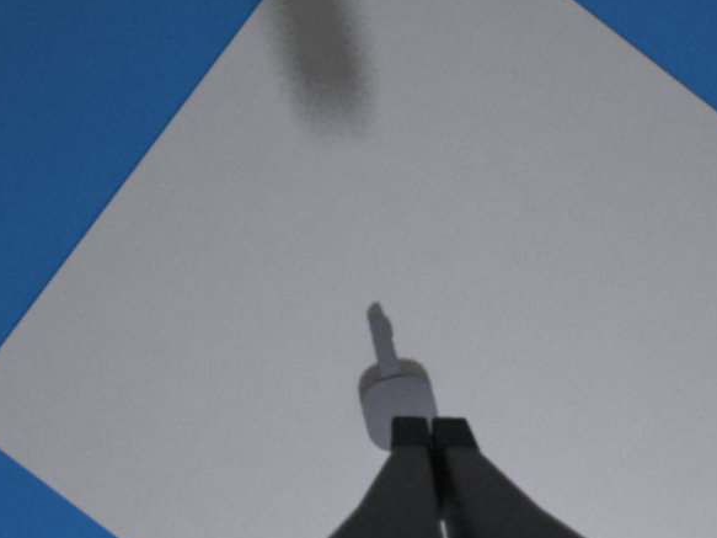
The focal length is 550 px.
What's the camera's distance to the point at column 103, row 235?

Approx. 20.9 cm

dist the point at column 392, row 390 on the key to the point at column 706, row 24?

Approx. 17.8 cm

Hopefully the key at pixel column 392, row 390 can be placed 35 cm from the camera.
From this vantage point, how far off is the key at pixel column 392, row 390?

Approx. 20.1 cm

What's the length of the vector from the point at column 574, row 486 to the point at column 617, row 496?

Approx. 1.7 cm

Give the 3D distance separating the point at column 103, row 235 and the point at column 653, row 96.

Approx. 21 cm

